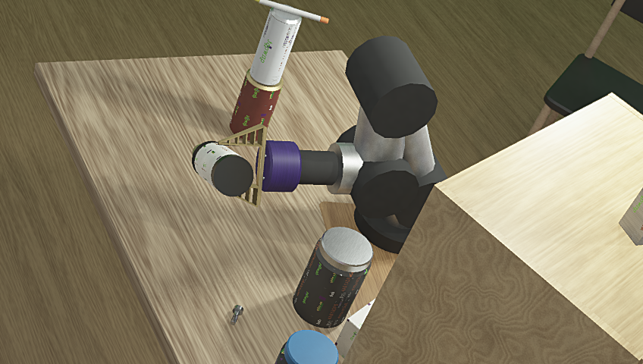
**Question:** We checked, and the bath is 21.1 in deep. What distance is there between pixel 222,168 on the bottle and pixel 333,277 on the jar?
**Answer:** 8.6 in

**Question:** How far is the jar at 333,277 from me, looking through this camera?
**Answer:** 57.8 in

